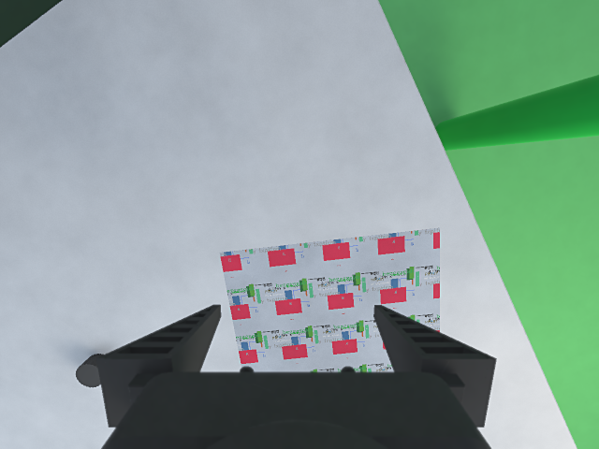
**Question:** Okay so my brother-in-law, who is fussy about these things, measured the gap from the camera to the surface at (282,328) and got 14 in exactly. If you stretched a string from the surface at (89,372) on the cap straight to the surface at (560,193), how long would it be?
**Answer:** approximately 64.6 in

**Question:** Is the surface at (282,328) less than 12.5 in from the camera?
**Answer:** no

